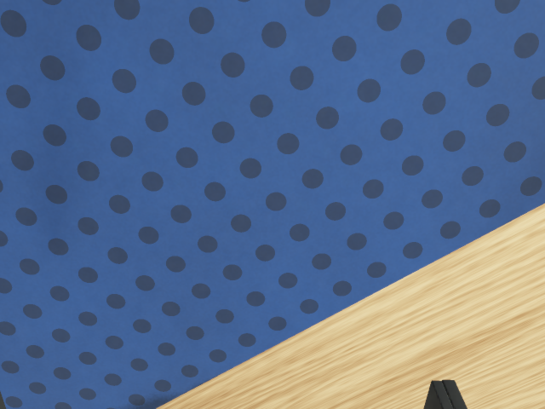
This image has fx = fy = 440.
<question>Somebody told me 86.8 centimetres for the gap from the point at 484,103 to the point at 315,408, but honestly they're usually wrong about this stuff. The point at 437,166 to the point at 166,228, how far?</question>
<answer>6.6 centimetres.</answer>
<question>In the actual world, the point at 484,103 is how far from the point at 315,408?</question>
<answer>105.1 centimetres.</answer>
